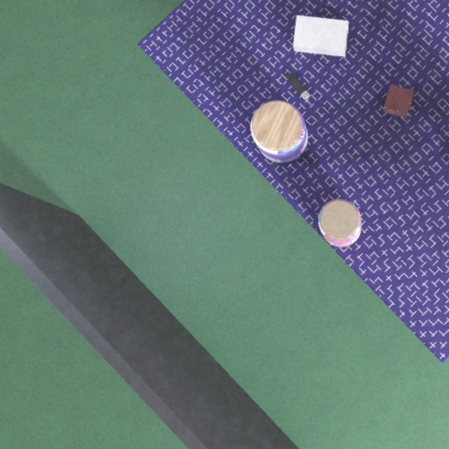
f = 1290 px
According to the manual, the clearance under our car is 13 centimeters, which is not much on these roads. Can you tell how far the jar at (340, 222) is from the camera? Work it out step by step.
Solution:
Actual span ≈ 6.5 cm
Endpoints: (318, 222), (360, 222)
Span in pixels = 360 − 318 = 42 px
Depth = focal length × actual span ÷ span in pixels = 1290 × 6.5 ÷ 42 = 199.6 cm
